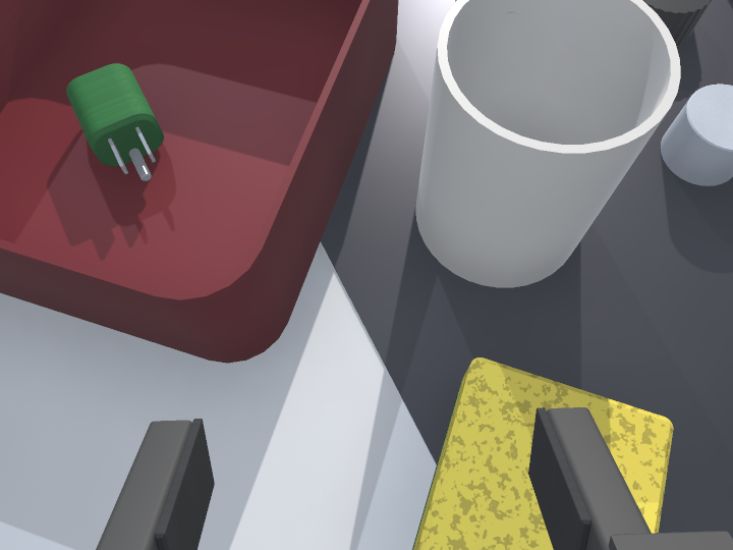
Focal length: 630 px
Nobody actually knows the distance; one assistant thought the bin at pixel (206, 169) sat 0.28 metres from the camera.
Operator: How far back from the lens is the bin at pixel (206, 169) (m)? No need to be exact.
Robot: 0.29 metres or so.
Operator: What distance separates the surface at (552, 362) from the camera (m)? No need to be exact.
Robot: I'd say 0.26 metres.
